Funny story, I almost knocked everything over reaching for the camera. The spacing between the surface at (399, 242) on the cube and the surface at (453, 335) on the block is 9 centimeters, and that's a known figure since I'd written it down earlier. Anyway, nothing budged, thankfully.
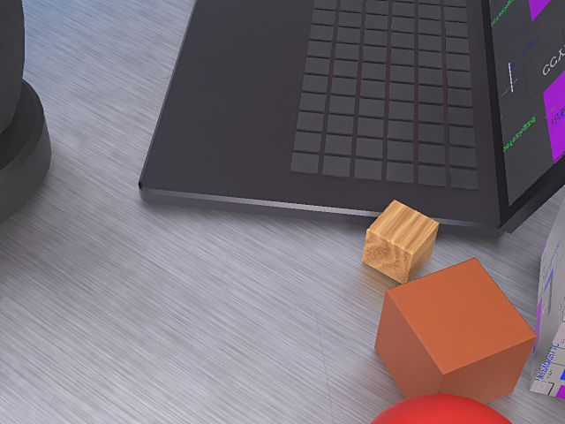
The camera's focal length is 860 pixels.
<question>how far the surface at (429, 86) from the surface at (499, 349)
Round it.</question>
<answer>I get 27 centimeters.</answer>
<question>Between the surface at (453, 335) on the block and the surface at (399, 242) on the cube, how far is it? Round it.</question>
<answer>According to the information above, 9 centimeters.</answer>
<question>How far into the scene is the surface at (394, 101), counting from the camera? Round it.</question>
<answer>64 centimeters.</answer>
